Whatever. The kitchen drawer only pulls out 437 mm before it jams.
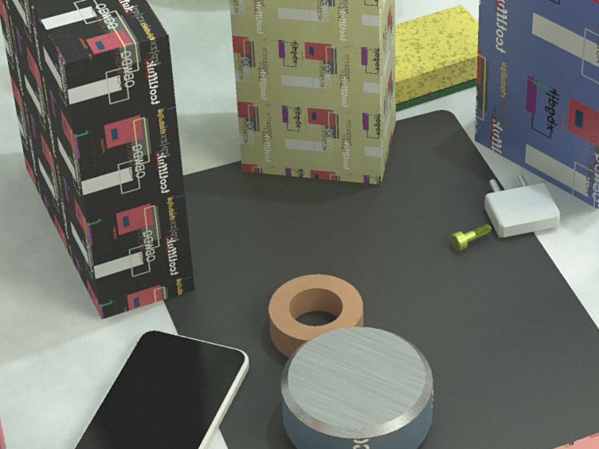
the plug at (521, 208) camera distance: 1187 mm.
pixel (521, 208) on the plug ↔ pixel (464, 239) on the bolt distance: 43 mm.
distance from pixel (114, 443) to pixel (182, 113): 305 mm.
